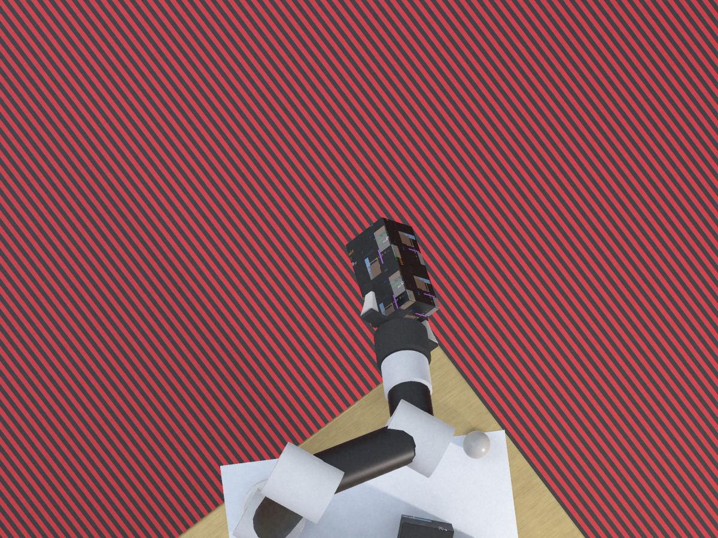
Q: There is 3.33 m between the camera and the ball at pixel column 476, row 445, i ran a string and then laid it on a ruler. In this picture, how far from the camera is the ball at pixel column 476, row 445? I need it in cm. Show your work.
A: Distance = 333.0 cm (your figure)
Answer: 333.0 cm
